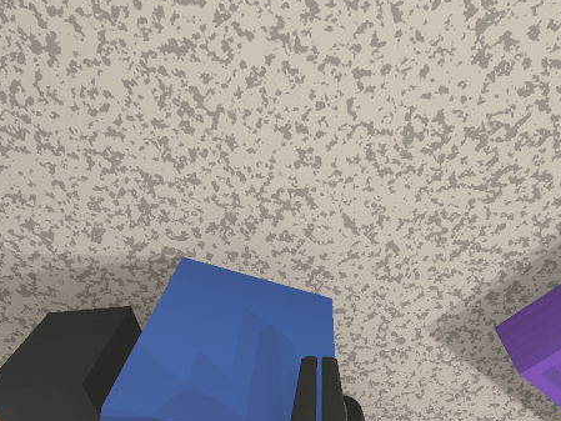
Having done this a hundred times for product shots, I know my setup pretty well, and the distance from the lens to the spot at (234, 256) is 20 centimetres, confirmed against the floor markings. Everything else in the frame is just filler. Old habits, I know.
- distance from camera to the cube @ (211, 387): 15 centimetres
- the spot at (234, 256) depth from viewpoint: 20 centimetres
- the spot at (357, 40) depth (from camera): 15 centimetres
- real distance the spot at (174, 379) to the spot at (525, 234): 17 centimetres
